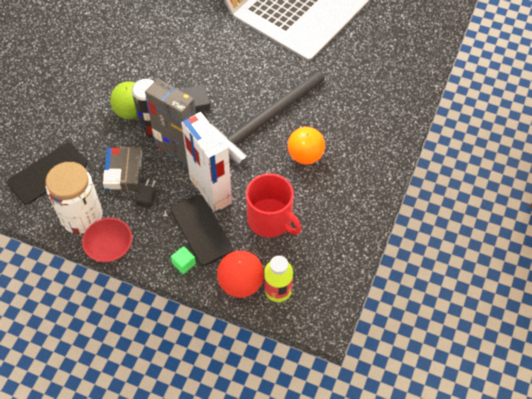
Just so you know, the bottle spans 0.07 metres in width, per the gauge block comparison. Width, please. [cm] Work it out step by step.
Real size = 7.0 cm (given)
Answer: 7.0 cm
